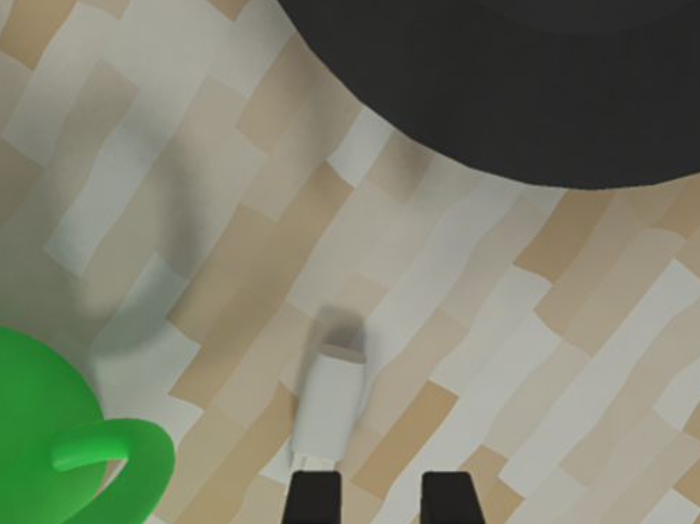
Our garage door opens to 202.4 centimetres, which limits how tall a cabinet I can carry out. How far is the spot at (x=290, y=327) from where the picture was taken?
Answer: The spot at (x=290, y=327) sits about 16.3 centimetres away.
